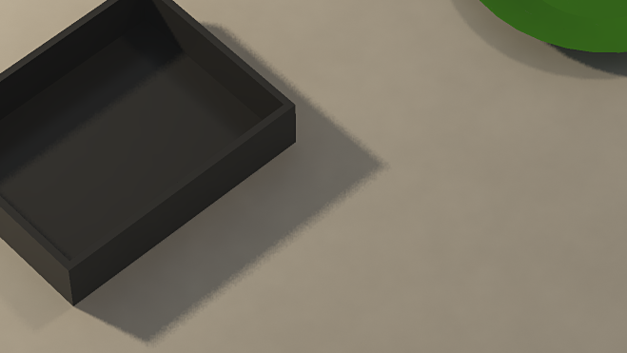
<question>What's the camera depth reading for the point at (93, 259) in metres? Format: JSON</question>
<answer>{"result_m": 2.1}</answer>
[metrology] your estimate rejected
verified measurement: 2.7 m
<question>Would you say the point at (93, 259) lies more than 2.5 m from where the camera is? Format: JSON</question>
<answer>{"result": true}</answer>
